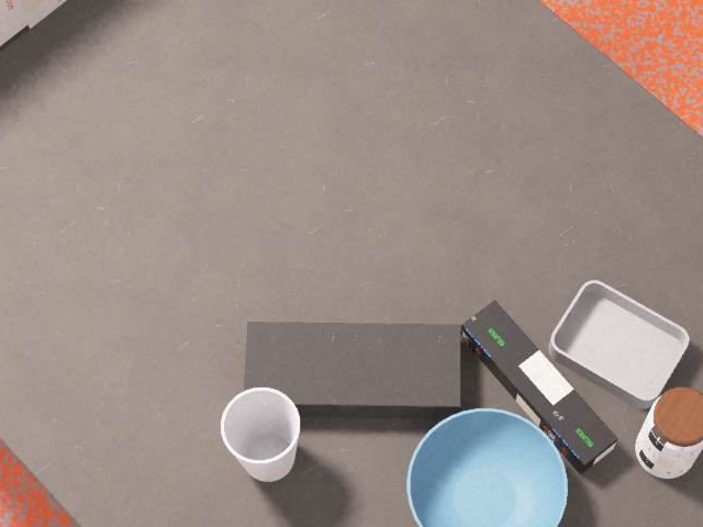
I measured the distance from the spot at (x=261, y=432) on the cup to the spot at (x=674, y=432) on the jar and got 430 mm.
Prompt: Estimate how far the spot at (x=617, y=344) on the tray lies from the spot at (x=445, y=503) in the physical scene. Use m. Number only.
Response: 0.26

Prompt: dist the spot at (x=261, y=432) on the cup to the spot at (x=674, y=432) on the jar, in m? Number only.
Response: 0.43

